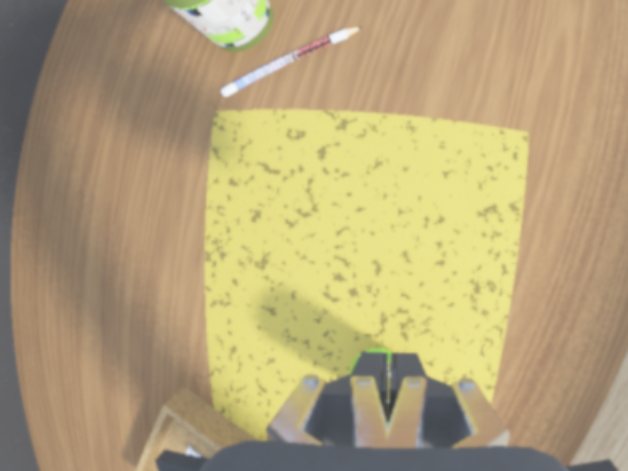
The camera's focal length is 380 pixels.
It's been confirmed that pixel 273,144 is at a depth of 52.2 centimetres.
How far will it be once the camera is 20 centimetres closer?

32.2 centimetres

